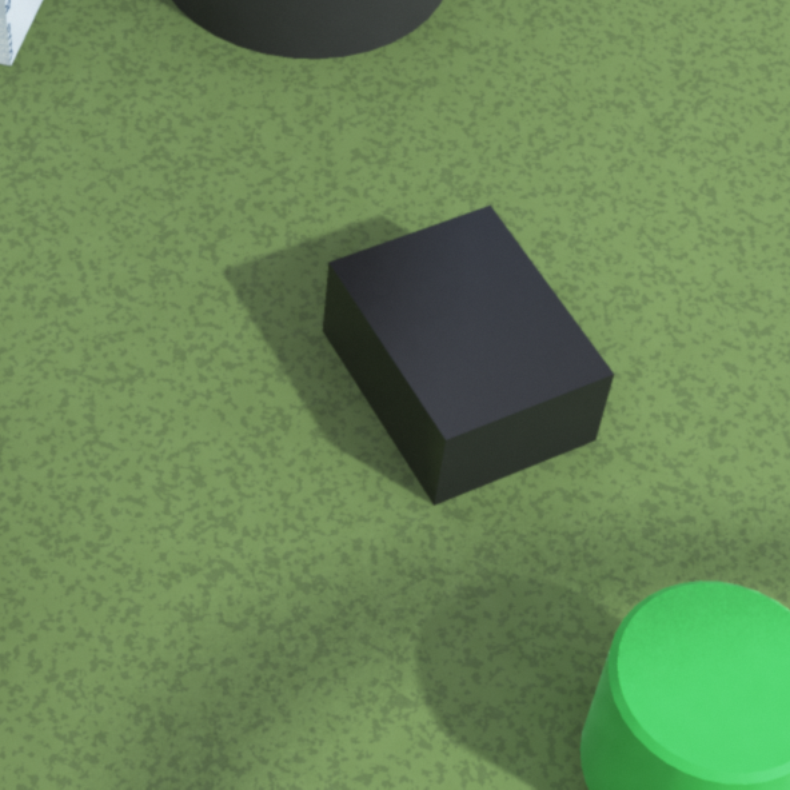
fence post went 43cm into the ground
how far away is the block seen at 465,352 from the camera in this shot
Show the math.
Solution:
Physical span ≈ 4.5 cm
Opposite edges: (373, 408), (554, 292)
Apparent span = √((554 − 373)² + (408 − 292)²) = 215 px
Focal length ≈ 2040 px
Distance from the camera = focal length × physical span ÷ apparent span = 2040 × 4.5 ÷ 215 = 42.7 cm
